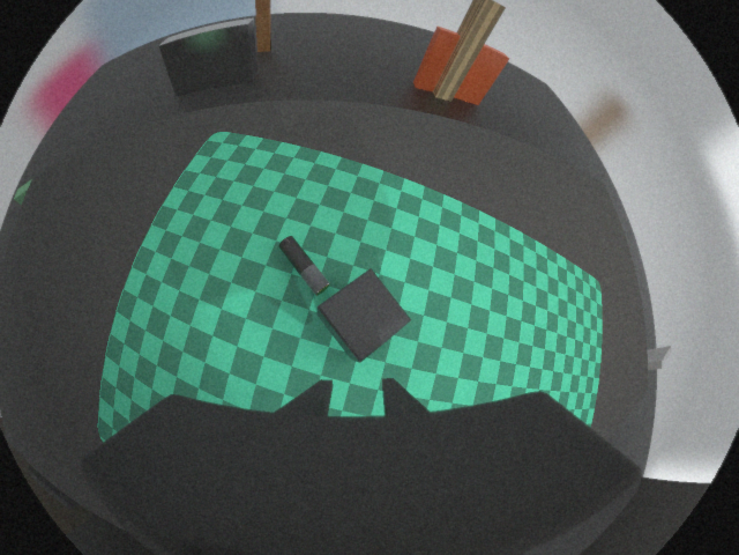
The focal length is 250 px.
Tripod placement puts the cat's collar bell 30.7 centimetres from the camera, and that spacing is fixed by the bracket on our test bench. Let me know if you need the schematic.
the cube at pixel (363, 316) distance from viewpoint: 14.9 centimetres
